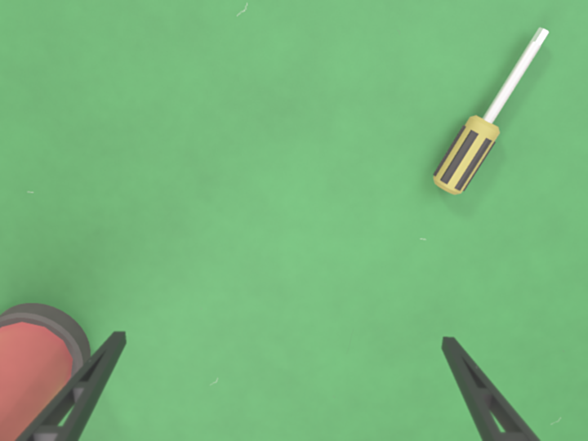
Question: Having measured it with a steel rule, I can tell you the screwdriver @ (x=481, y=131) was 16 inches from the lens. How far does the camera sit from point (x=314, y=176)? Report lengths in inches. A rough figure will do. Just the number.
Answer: 18

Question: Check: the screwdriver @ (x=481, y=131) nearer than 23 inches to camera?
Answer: yep

